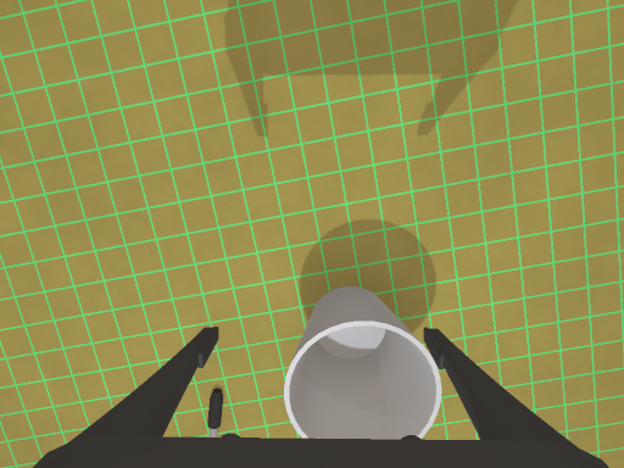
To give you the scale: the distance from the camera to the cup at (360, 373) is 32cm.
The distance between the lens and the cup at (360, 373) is 32cm.
